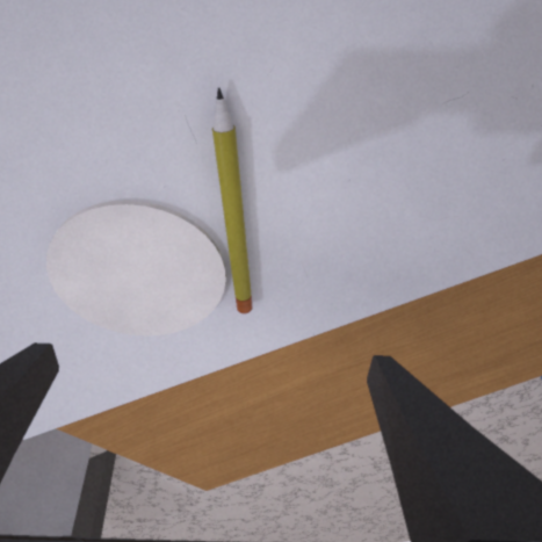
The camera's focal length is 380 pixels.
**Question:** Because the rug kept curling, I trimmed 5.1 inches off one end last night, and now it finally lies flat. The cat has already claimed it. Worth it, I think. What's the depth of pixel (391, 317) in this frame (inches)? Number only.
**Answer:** 10.5

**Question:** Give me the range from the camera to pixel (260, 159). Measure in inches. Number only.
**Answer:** 7

